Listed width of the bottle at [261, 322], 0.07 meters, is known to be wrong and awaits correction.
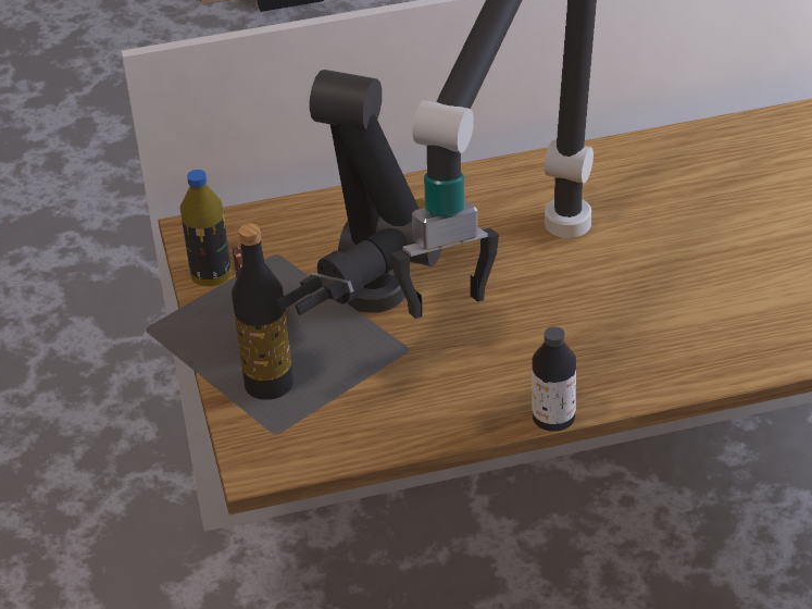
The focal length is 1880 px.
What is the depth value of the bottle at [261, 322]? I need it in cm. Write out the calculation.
Real size ≈ 6.4 cm
Endpoints: (235, 315), (278, 309)
Apparent size = sqrt((278 - 235)^2 + (315 - 309)^2) = 43 px
Distance from the camera = focal length * real size / apparent size = 1880 * 6.4 / 43 = 279.8 cm
